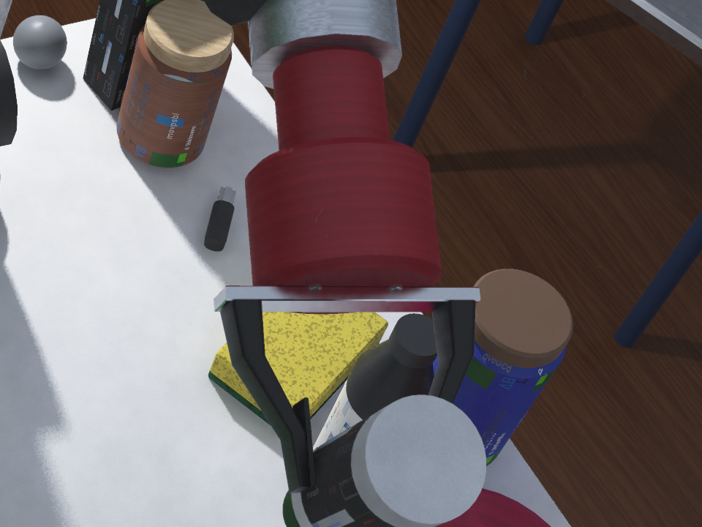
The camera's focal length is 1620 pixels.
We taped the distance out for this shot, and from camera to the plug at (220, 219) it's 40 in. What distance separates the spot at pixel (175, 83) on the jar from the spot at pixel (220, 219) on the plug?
Around 3.7 in
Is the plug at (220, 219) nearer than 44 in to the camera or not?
Yes
